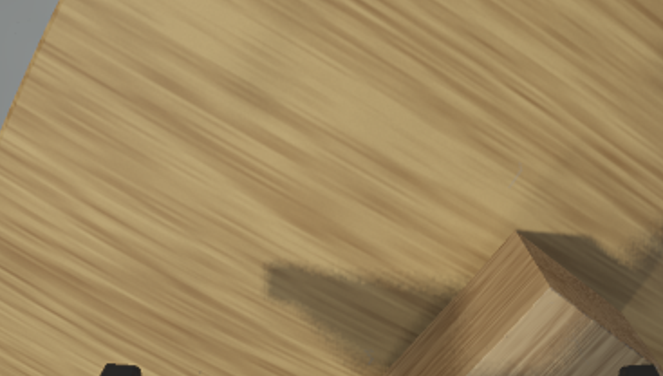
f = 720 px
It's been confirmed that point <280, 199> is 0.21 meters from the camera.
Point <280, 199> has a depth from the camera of 0.21 meters.
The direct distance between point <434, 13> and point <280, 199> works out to 0.07 meters.
